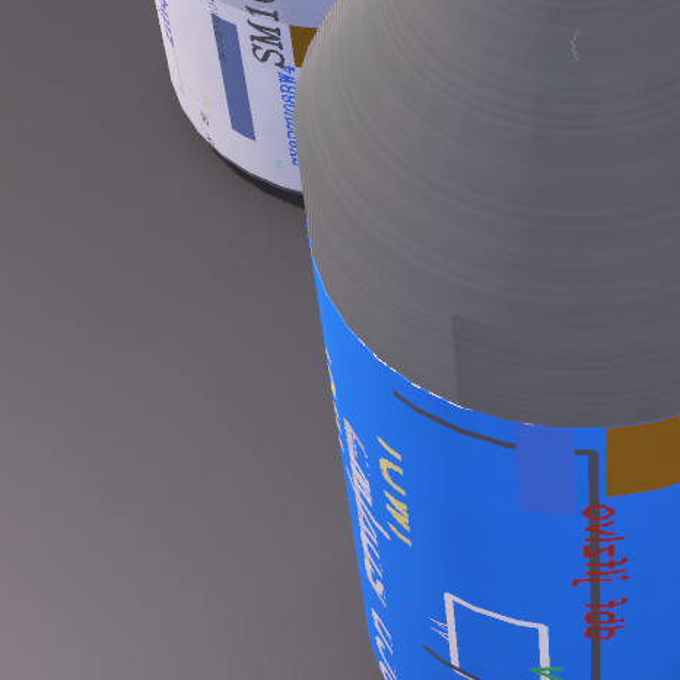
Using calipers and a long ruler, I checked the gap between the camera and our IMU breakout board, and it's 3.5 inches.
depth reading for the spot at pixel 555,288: 10.6 inches
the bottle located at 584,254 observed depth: 10.5 inches
